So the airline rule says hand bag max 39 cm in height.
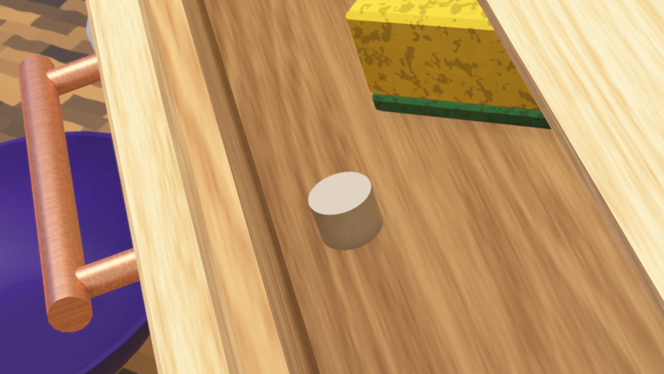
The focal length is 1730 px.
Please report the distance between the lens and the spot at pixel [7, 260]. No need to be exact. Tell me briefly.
About 79 cm.
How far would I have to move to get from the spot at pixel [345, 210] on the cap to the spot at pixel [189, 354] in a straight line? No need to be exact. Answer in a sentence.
I'd say 20 cm.
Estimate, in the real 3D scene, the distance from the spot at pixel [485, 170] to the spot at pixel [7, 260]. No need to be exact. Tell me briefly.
Approximately 33 cm.
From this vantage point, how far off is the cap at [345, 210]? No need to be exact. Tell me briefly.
Maybe 50 cm.
